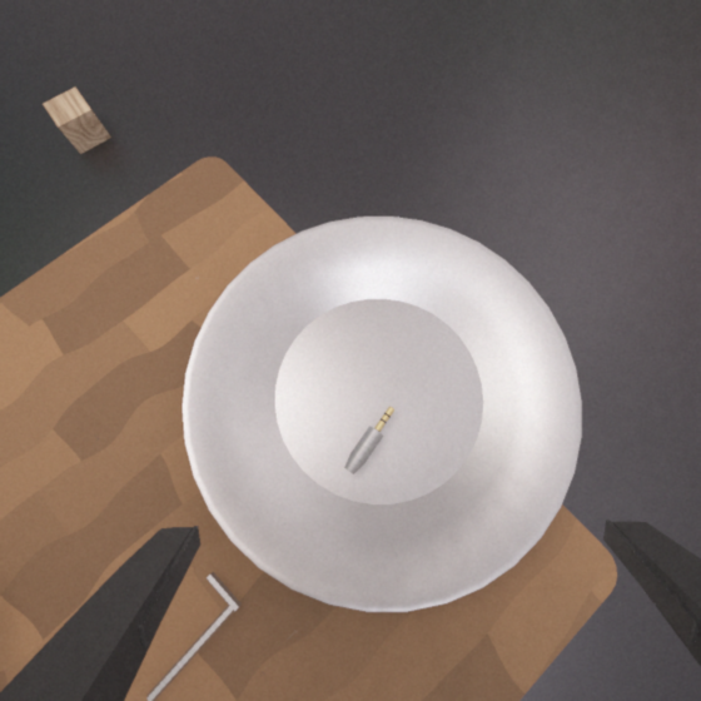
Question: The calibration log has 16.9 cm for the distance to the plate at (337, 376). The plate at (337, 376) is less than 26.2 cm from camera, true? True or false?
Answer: true

